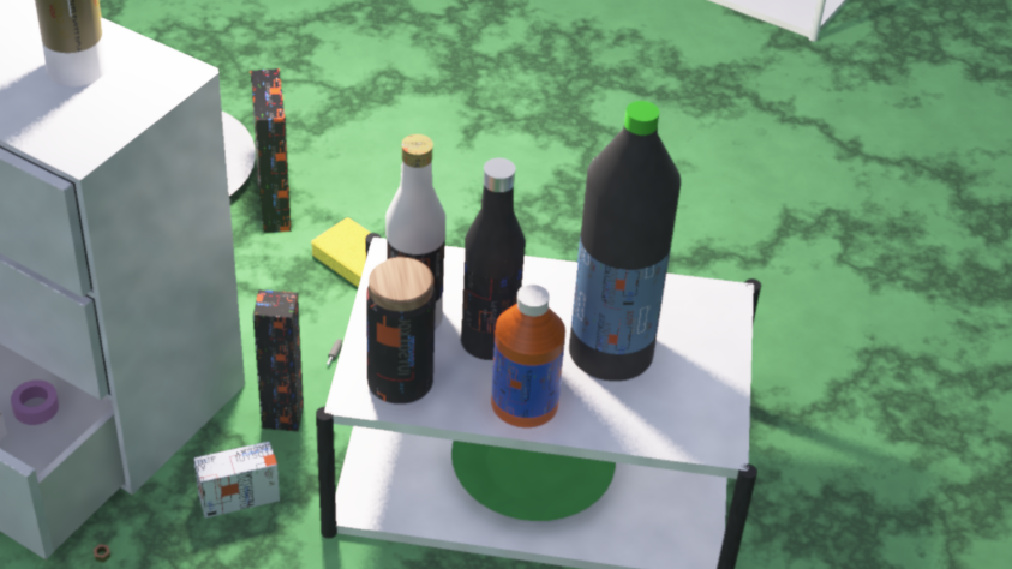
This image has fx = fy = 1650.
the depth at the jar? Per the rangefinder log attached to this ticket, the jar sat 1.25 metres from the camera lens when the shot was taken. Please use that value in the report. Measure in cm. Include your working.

Depth ≈ 125.0 cm (given)
There's nothing to calculate: the depth is 125.0 cm.
